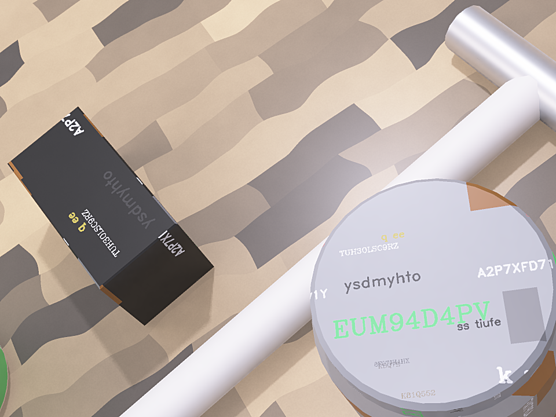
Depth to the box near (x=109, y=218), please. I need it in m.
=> 0.424 m
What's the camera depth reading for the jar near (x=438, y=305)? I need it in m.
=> 0.284 m
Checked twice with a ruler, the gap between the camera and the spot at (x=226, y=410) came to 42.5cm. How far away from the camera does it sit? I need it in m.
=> 0.425 m
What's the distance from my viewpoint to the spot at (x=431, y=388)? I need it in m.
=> 0.273 m
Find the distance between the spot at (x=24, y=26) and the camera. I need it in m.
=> 0.574 m
